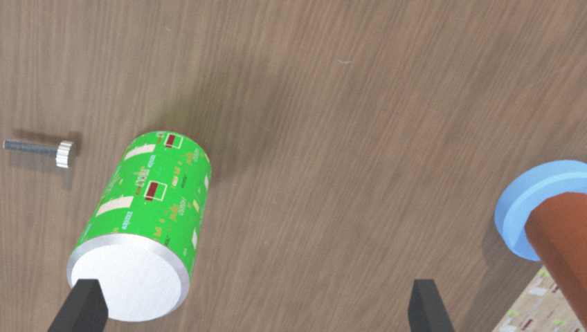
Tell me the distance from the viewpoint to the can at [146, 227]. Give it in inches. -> 10.1 in
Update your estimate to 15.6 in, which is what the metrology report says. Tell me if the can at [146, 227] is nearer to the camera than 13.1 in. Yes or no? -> no
